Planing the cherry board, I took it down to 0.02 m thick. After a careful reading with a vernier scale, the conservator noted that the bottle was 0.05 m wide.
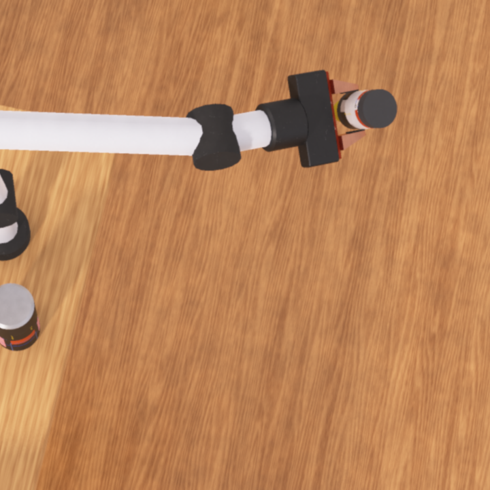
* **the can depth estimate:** 2.21 m
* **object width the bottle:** 0.05 m
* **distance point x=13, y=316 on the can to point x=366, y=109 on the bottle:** 0.58 m
